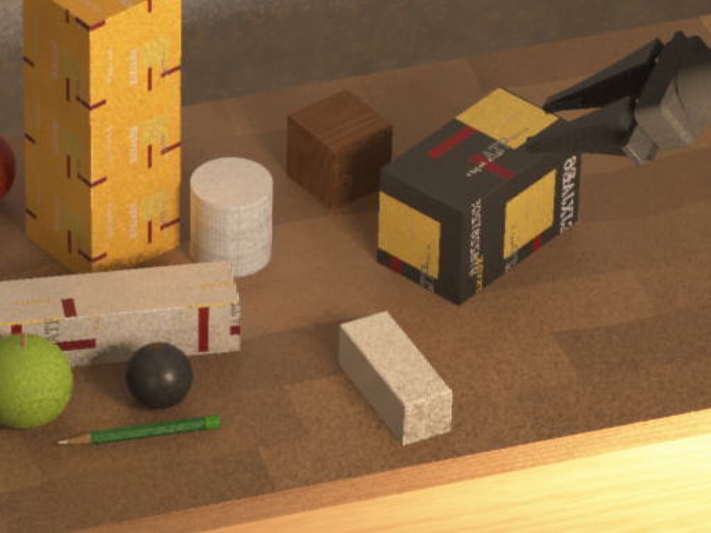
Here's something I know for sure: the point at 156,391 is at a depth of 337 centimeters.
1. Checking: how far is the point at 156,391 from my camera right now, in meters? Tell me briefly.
In camera coordinates, the point at 156,391 has a depth of 3.37 meters.
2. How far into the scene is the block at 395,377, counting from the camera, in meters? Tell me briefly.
The block at 395,377 is at a depth of 3.37 meters.
